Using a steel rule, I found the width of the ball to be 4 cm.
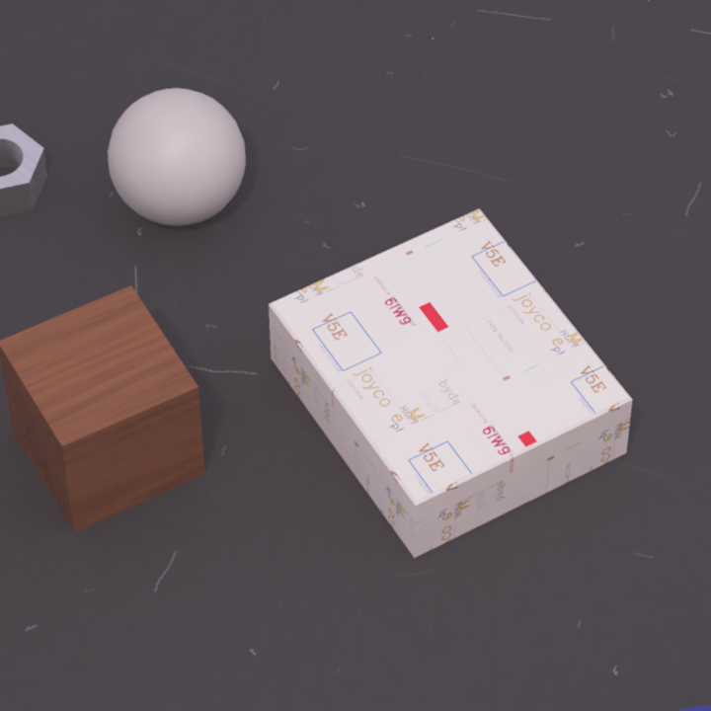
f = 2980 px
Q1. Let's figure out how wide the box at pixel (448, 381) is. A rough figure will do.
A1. 7 cm

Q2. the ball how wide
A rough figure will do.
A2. 4 cm

